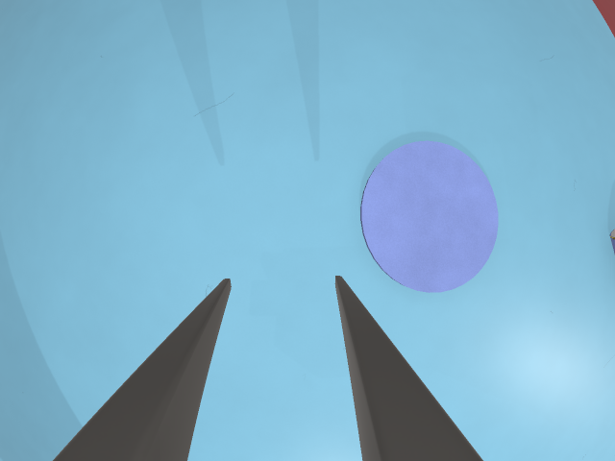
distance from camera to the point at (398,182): 18 centimetres.
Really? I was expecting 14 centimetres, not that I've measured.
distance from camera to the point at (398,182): 18 centimetres.
